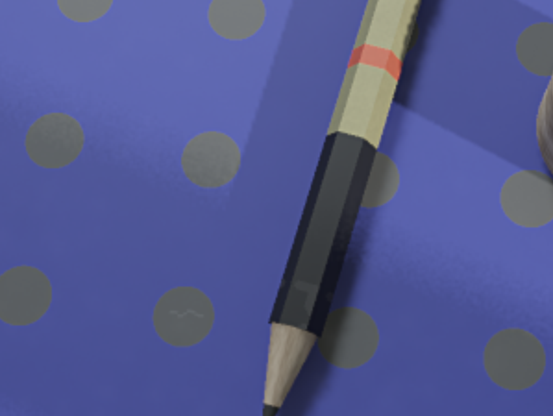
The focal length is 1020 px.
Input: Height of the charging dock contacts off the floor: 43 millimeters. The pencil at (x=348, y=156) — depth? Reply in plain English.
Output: 174 millimeters from the camera.
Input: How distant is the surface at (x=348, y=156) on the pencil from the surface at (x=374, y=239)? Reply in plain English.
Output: Roughly 16 millimeters.
